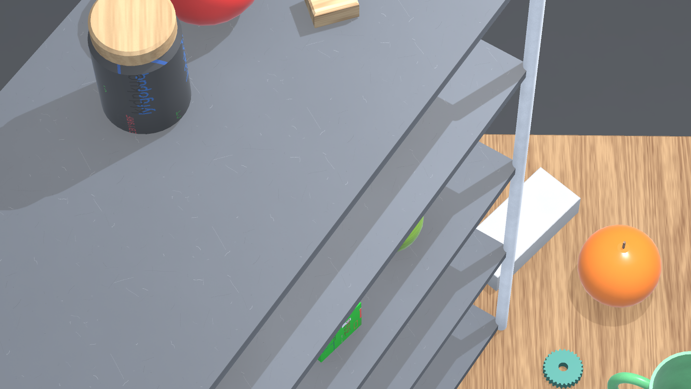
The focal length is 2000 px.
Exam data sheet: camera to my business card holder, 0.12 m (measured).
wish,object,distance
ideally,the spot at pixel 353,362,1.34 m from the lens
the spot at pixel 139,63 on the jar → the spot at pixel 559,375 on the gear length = 0.75 m
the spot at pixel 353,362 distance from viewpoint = 1.57 m
